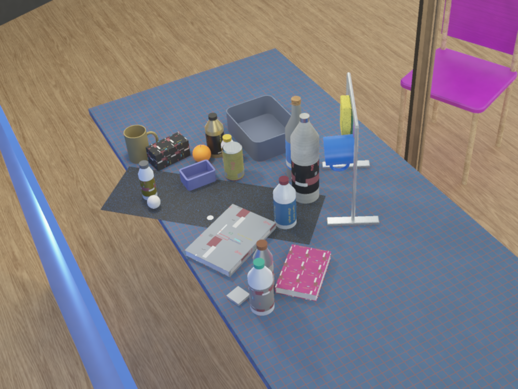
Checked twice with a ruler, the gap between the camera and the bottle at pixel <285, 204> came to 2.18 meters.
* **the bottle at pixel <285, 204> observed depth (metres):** 2.18
